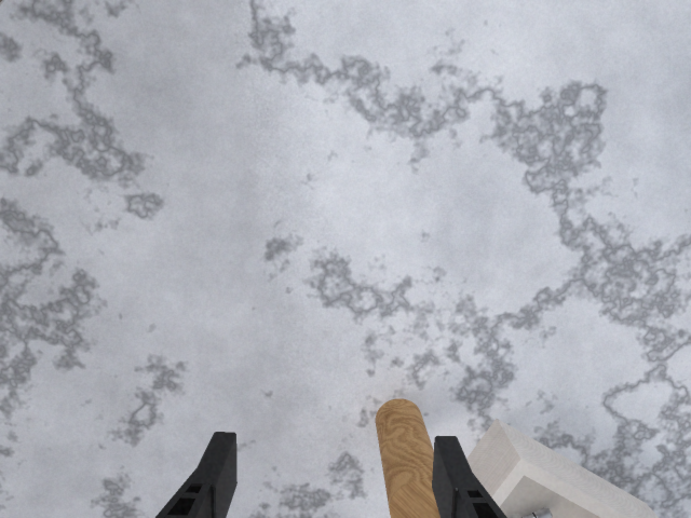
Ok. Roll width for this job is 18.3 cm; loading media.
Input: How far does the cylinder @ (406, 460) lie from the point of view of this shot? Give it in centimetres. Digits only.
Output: 23.6
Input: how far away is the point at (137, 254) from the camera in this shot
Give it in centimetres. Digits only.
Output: 26.9
